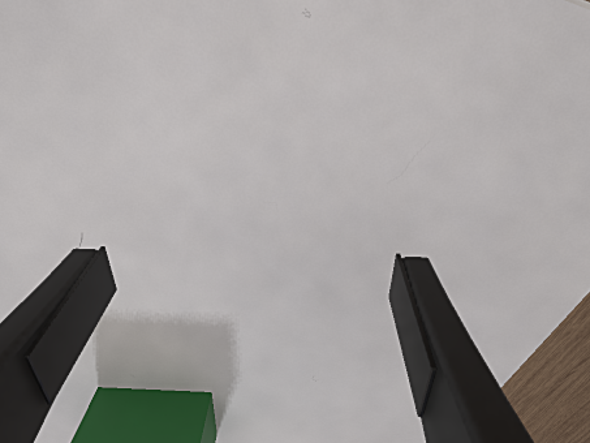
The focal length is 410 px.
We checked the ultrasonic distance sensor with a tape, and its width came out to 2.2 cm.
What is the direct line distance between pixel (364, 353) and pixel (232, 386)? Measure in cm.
7.3 cm
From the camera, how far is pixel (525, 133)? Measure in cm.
14.2 cm
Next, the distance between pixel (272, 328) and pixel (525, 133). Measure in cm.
13.5 cm
